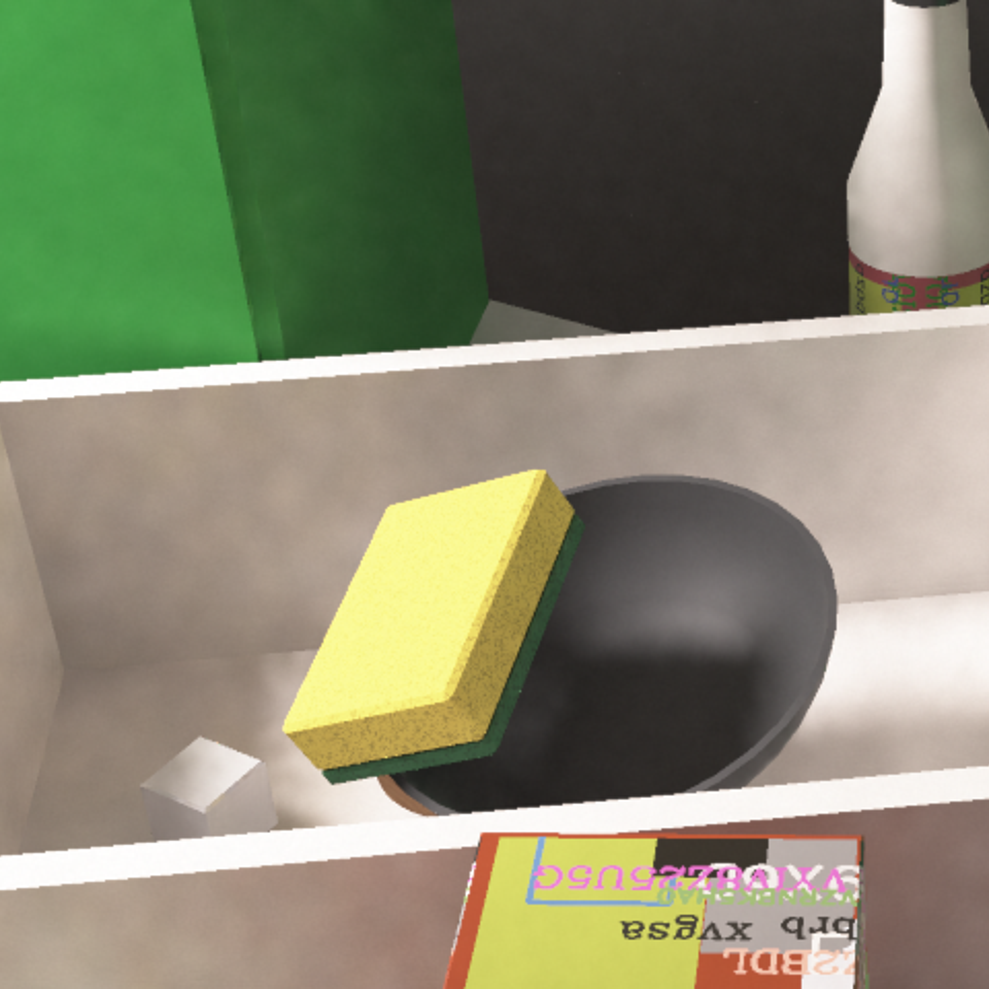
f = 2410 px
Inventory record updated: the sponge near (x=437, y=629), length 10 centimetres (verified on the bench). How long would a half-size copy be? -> 5 centimetres
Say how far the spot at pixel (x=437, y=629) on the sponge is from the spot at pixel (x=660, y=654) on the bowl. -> 10.2 centimetres
